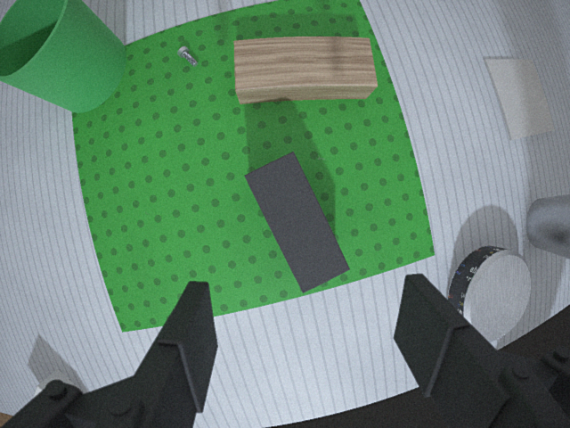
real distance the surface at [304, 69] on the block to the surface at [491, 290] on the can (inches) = 8.9
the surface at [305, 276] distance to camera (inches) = 7
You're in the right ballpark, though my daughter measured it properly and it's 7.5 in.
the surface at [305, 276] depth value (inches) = 7.5
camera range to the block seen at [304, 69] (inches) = 7.9
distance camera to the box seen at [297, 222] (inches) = 7.4
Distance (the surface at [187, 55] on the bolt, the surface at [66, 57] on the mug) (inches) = 4.1
